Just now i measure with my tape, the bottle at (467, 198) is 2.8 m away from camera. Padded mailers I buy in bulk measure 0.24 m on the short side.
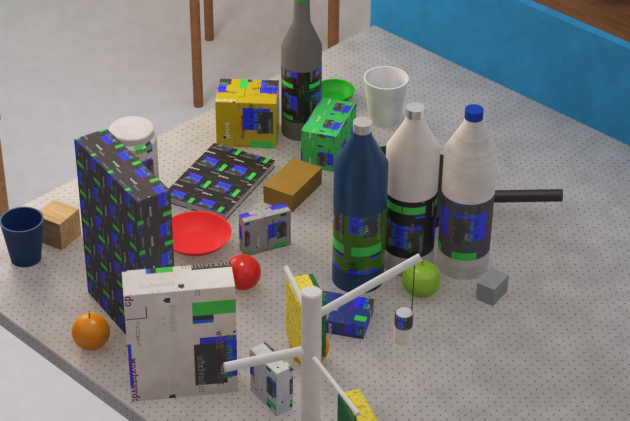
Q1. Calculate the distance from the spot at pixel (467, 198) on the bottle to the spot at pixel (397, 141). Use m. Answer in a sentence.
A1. I get 0.16 m.

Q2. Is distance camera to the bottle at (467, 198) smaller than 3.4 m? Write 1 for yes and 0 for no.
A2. 1

